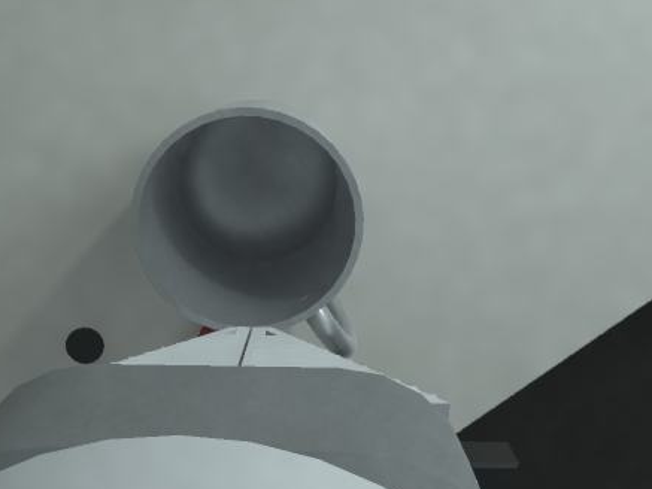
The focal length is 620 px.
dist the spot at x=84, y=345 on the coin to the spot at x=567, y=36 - 0.29m.
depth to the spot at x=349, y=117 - 0.305m.
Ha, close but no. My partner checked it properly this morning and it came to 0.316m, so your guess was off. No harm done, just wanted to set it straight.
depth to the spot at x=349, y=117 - 0.316m.
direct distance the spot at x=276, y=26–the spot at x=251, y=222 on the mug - 0.101m.
